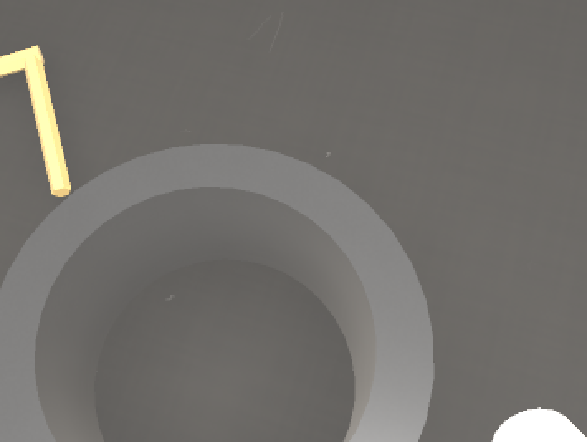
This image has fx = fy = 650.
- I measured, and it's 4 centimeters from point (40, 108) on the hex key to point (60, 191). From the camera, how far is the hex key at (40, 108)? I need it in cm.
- approximately 26.7 cm
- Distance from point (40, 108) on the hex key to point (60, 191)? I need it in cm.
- 4 cm
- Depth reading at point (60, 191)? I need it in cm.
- approximately 25.3 cm
